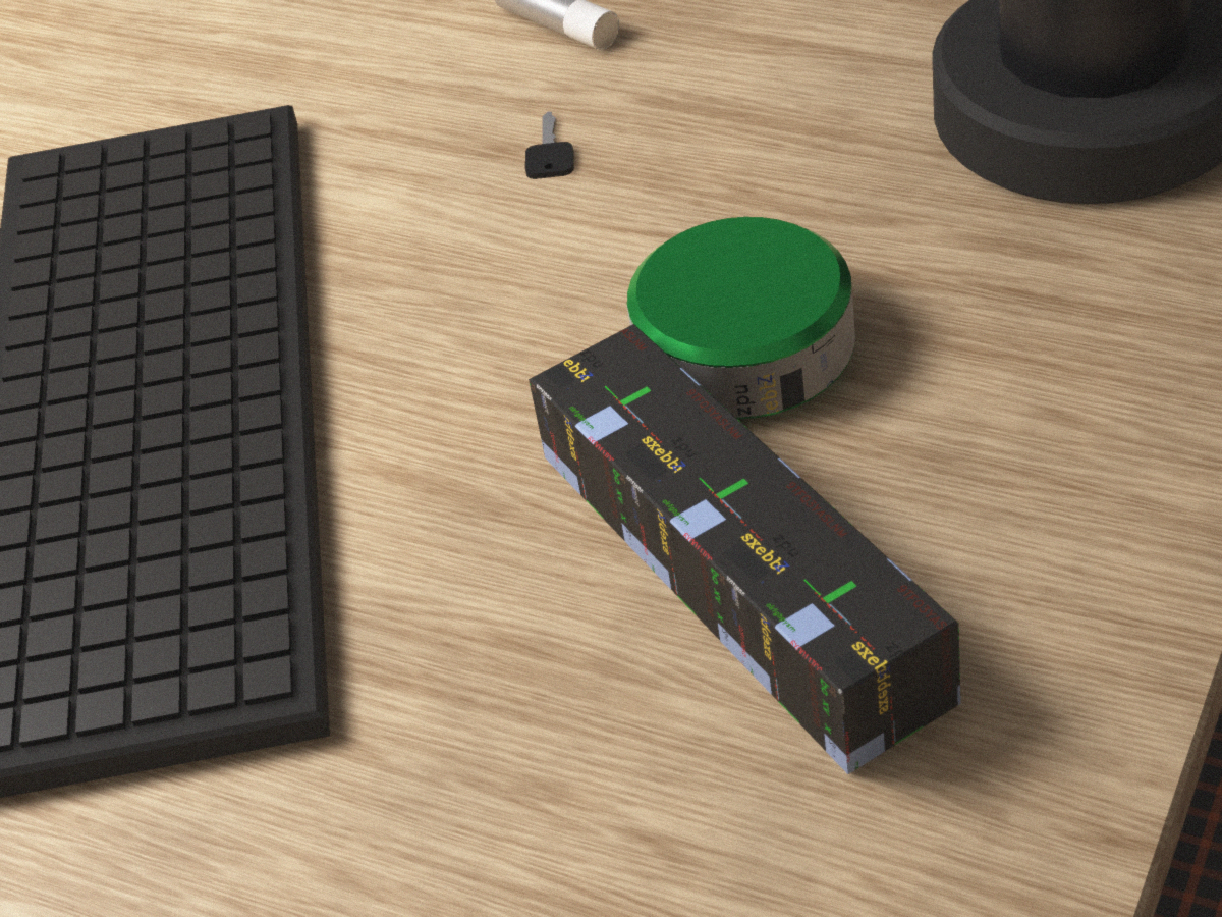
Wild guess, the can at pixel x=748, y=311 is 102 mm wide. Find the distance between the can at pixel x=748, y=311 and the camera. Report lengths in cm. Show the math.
Real size ≈ 8.6 cm
Endpoints: (676, 235), (838, 378)
Size in pixels = √((838 - 676)² + (378 - 235)²) = 216 px
Focal length ≈ 2170 px
Depth = focal length · real size / size in pixels = 2170 · 8.6 / 216 = 86.4 cm
